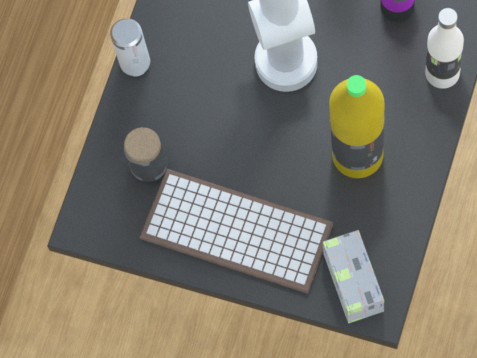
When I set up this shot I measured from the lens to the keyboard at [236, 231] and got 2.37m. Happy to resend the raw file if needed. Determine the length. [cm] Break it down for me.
Depth ≈ 237.0 cm (your figure)
Opposite edges: (153, 203), (320, 258)
Span in pixels = √((320 - 153)² + (258 - 203)²) = 176 px
Focal length ≈ 1810 px
Physical span = depth × span in pixels / focal length = 237.0 × 176 / 1810 = 23.0 cm
